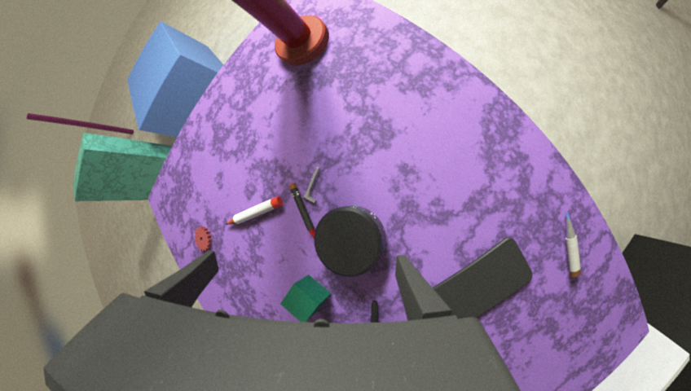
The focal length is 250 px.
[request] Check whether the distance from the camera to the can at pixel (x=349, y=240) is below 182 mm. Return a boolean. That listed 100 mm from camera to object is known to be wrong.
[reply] false
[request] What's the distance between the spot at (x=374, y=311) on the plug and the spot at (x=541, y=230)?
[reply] 238 mm
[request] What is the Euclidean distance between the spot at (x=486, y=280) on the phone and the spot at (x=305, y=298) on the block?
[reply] 226 mm
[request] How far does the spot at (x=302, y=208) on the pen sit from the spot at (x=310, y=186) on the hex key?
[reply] 32 mm
